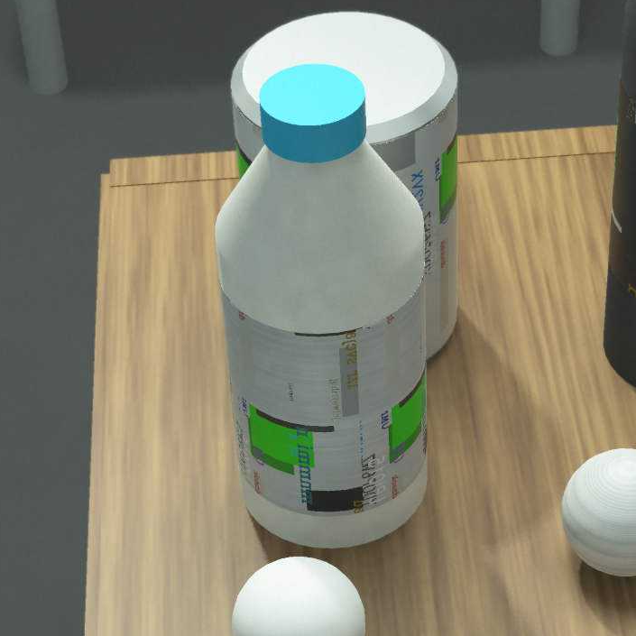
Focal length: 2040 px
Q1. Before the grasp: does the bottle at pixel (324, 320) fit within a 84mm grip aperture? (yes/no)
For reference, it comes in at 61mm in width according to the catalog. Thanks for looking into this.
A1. yes

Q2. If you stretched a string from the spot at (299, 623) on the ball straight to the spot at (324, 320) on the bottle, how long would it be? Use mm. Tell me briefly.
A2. I get 88mm.

